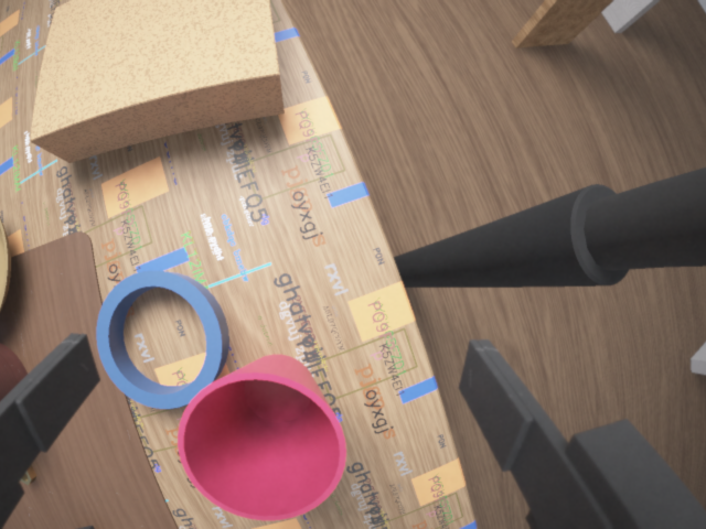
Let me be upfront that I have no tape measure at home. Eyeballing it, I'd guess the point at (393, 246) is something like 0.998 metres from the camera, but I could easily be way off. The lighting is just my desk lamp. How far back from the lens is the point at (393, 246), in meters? 1.127
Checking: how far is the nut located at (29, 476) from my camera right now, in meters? 0.2
